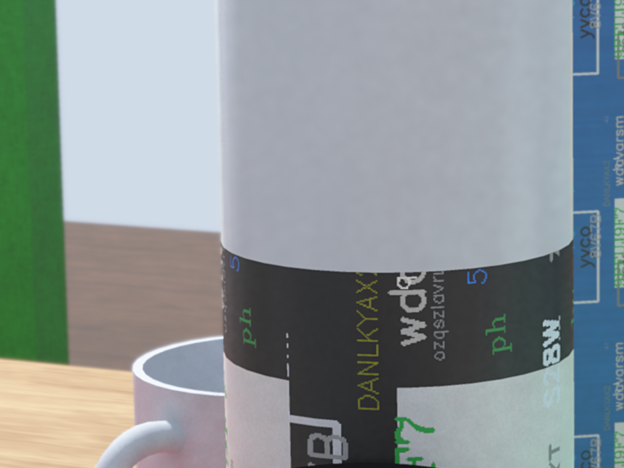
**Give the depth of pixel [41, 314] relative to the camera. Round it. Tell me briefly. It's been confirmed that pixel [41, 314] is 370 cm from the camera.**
370 cm, going by the figure you gave.

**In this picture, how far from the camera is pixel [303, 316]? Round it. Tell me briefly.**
Depth: 78 cm.

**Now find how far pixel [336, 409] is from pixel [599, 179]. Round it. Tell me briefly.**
It comes to 28 cm.

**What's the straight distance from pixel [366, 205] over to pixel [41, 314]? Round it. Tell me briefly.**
296 cm

